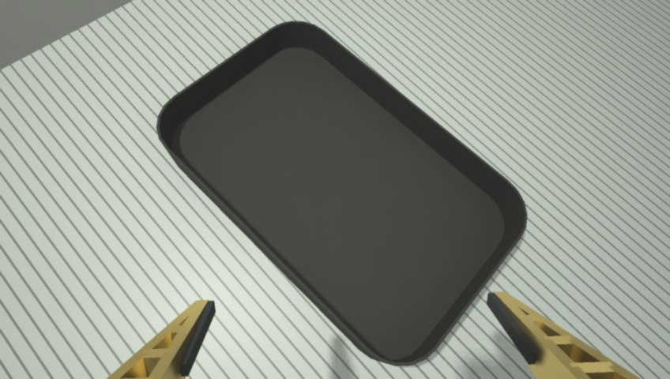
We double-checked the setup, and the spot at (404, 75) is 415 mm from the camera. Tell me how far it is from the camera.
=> 415 mm.
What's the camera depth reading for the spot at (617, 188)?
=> Roughly 387 mm.
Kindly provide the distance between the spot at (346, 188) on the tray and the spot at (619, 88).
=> Roughly 344 mm.
